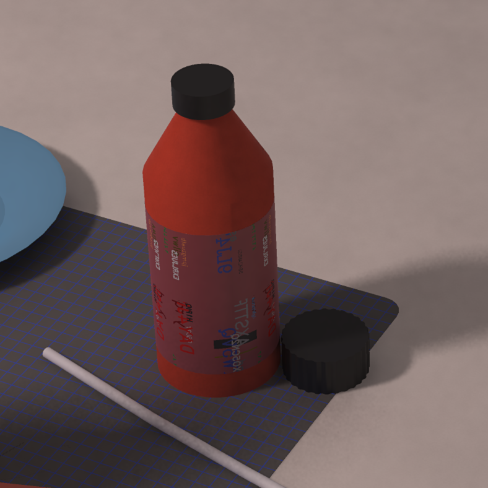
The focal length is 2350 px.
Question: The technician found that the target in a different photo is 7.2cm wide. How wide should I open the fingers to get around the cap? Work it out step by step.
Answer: Distance from the camera ≈ 117.8 cm
Opposite edges: (282, 351), (369, 351)
Size in the image = 369 - 282 = 87 px
Actual size = distance from the camera × size in the image / focal length = 117.8 × 87 / 2350 = 4.4 cm
